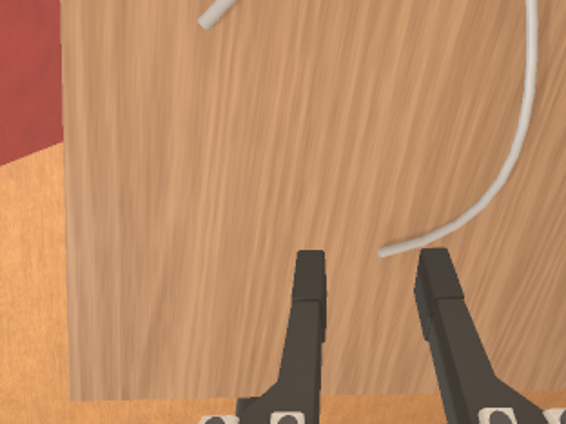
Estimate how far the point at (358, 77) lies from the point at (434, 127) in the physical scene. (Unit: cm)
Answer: 6.2
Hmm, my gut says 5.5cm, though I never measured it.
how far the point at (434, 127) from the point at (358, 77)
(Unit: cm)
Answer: 6.2
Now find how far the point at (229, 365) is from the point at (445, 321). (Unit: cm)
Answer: 22.3
